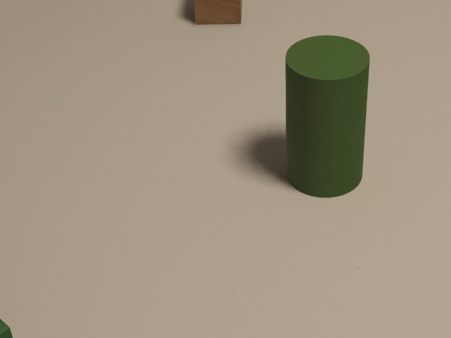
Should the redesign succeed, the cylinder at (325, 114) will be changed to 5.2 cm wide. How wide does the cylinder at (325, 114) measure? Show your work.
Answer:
Distance from the camera ≈ 50.1 cm
Edges: (285, 116), (366, 116)
Size in the image = 366 - 285 = 81 px
Focal length ≈ 890 px
Physical size = distance from the camera * size in the image / focal length = 50.1 * 81 / 890 = 4.6 cm
